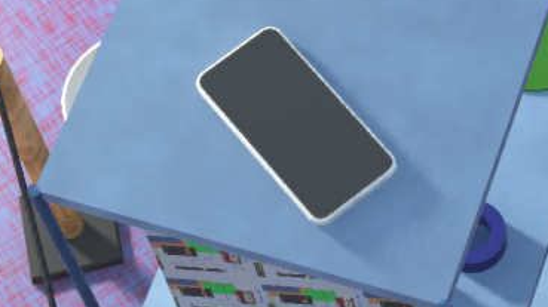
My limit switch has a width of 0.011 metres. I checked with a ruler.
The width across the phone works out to 0.07 metres.
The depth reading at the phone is 1.65 metres.
